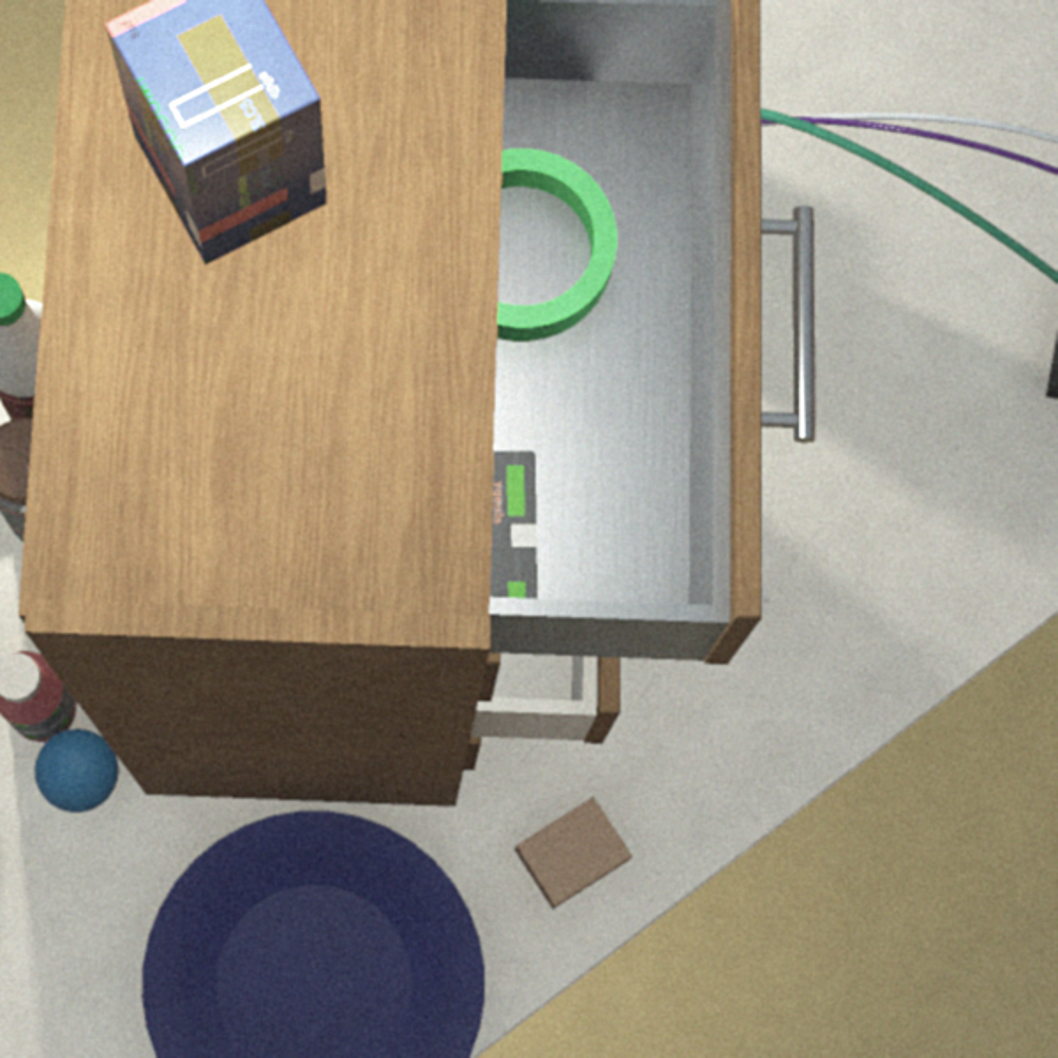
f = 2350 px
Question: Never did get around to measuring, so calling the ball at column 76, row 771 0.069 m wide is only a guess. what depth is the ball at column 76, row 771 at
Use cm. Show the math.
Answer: True size ≈ 5.5 cm
Edge pixels: (34, 770), (117, 770)
Size in pixels = 117 - 34 = 83 px
Distance from the camera = focal length × true size / size in pixels = 2350 × 5.5 / 83 = 155.7 cm
